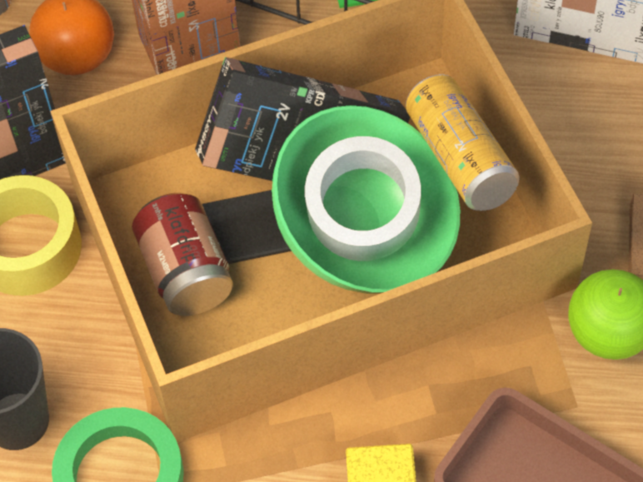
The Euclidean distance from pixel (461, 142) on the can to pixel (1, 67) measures 0.4 meters.
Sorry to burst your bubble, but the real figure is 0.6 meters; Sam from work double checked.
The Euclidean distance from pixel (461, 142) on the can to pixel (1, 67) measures 0.6 meters.
